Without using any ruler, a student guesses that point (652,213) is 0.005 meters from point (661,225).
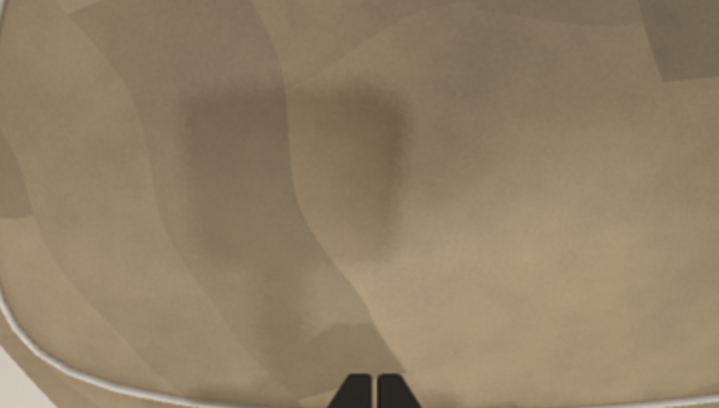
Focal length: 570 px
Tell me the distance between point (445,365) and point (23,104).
approx 0.144 meters

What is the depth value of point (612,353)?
It's roughly 0.168 meters from the lens.

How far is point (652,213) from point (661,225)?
That's roughly 0.006 meters.

